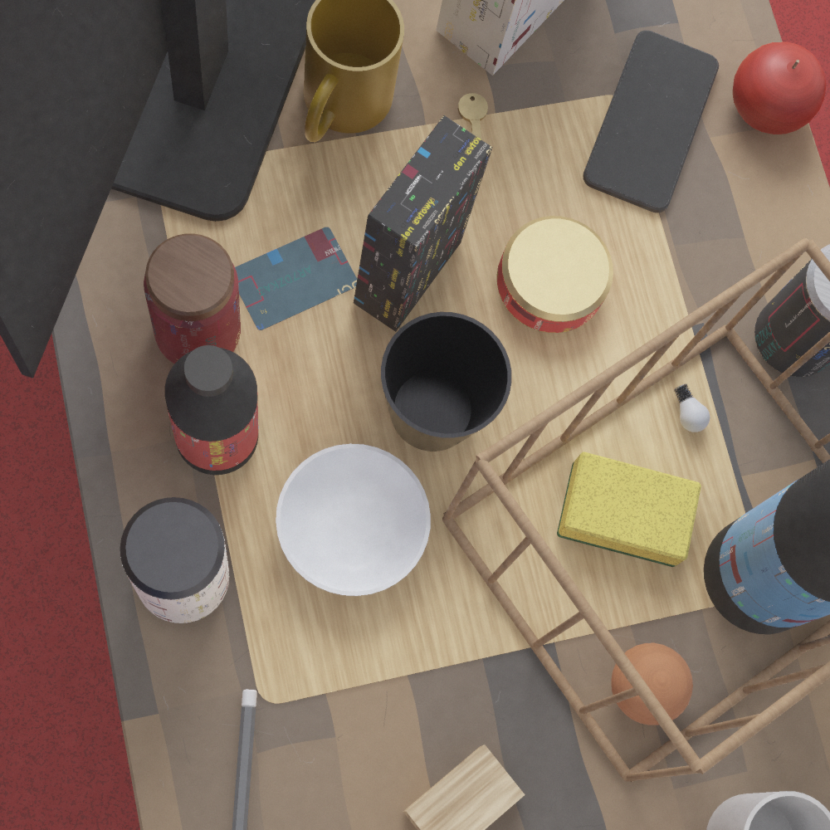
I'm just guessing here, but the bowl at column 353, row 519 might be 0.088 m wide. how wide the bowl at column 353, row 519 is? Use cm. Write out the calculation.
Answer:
Distance from the camera ≈ 103.8 cm
Edges: (285, 554), (420, 486)
Apparent size = √((420 - 285)² + (554 - 486)²) = 151 px
Focal length ≈ 1460 px
Real size = distance from the camera × apparent size / focal length = 103.8 × 151 / 1460 = 10.7 cm
